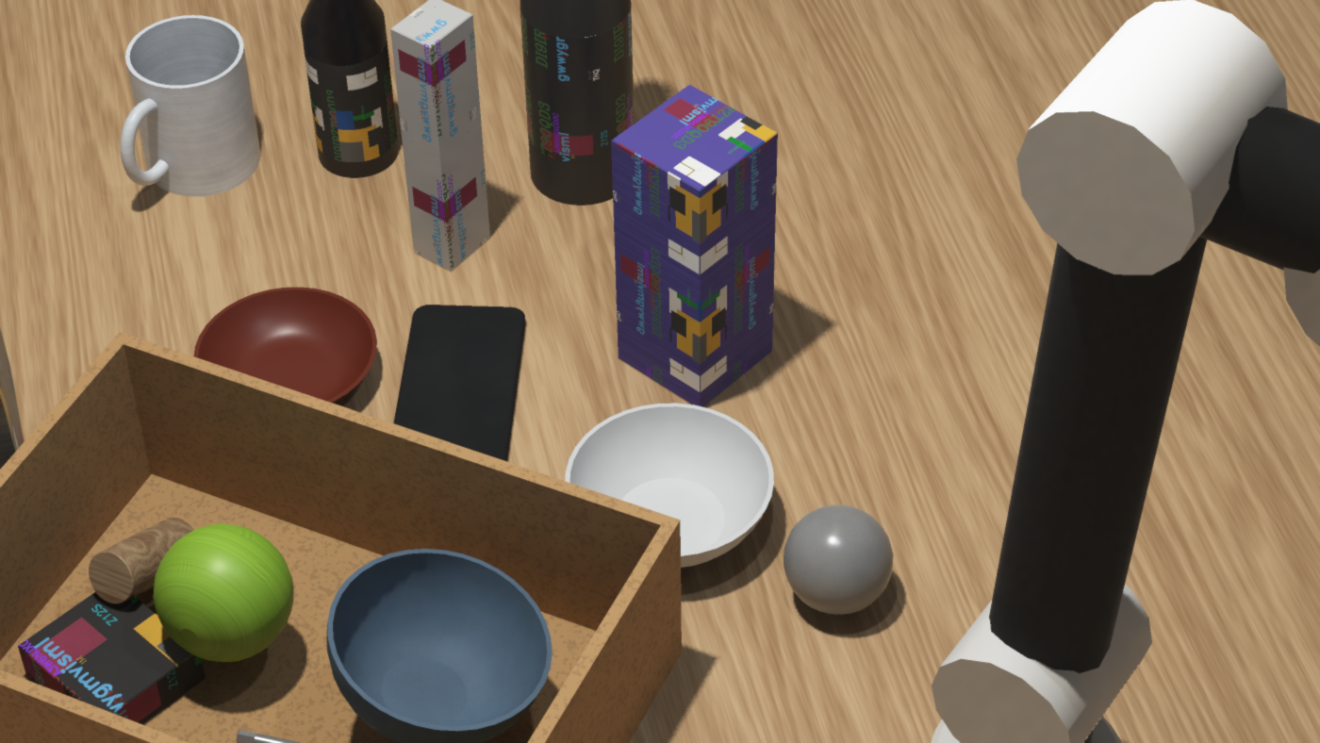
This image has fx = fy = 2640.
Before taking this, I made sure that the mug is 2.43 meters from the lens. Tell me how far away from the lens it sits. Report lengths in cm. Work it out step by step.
Distance from the camera ~ 243.0 cm (your figure)
Answer: 243.0 cm
